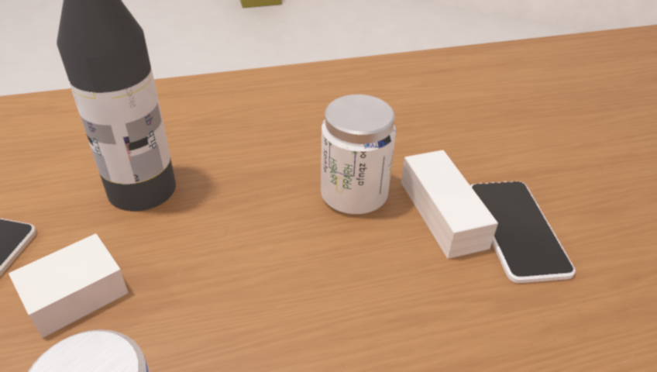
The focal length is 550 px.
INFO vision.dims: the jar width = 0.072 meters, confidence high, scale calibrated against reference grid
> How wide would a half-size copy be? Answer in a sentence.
Going by the figure you gave, it's 0.036 meters.
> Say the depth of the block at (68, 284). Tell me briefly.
0.481 meters from the camera.
